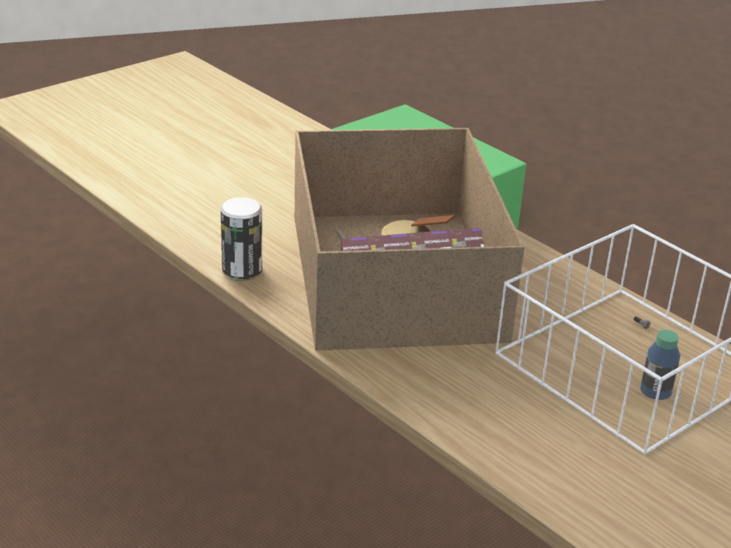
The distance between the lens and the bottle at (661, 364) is 1.65 m.
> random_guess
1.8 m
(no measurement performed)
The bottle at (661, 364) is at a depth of 1.65 m.
